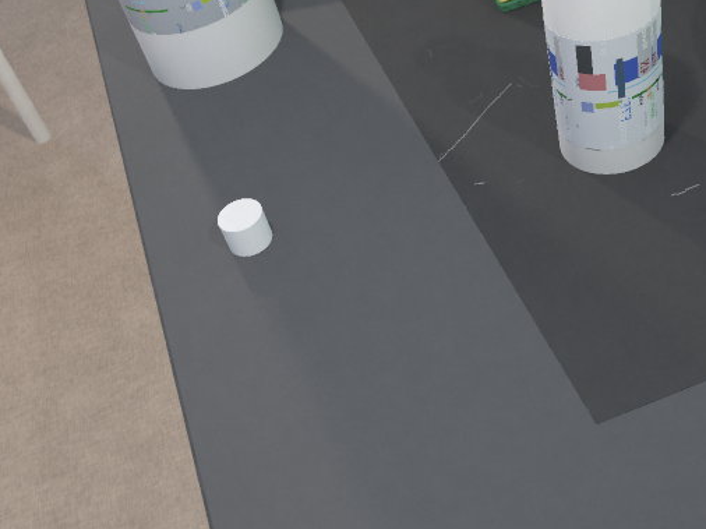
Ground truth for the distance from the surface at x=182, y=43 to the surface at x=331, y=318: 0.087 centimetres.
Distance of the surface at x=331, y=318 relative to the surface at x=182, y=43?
I think there's been a mix-up: it looks like 22.1 centimetres, not 0.087 centimetres.
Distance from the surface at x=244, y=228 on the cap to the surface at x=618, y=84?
18.3 centimetres
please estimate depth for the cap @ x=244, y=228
48.7 centimetres
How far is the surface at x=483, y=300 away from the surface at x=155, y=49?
27.5 centimetres
